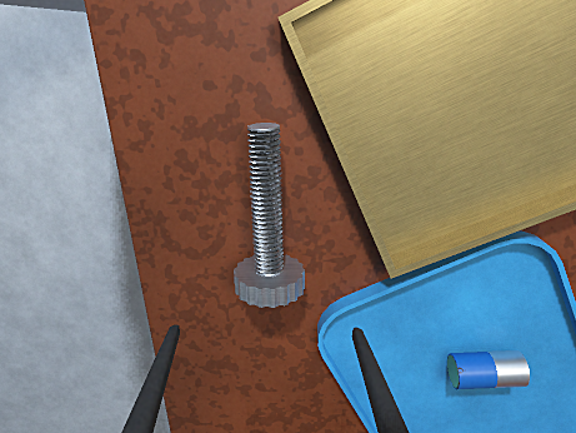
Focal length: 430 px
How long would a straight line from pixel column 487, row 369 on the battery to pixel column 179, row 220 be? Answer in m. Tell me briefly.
About 0.25 m.

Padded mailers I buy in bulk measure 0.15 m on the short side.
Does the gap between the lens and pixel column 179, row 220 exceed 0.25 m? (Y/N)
Y

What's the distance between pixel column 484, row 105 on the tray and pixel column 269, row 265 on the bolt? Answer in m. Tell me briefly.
roughly 0.17 m

